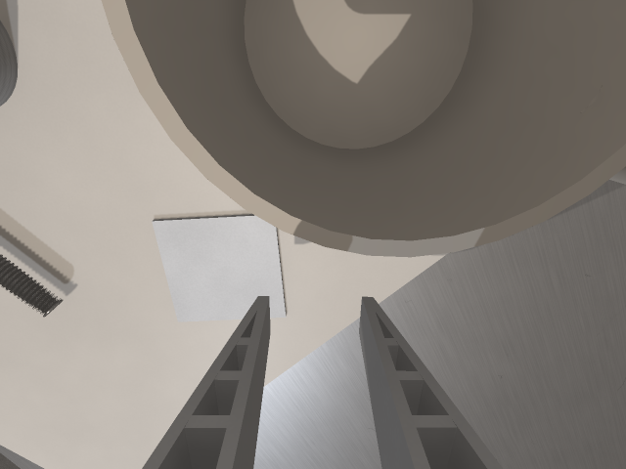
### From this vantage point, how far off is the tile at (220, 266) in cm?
~15.7 cm

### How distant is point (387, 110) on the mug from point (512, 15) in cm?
~4.5 cm

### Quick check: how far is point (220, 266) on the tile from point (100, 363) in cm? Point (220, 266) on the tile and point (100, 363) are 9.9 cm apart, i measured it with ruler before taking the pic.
9.9 cm

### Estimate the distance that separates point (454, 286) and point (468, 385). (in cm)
~6.9 cm

